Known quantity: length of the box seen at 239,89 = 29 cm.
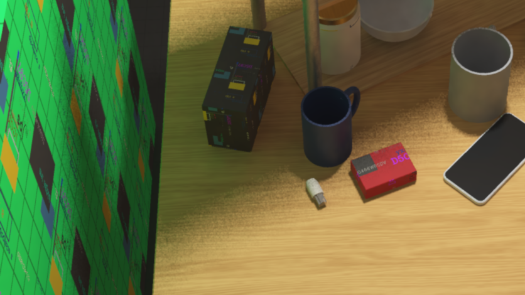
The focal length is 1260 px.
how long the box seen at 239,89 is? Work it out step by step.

True size = 29.0 cm (as stated)
Answer: 29.0 cm
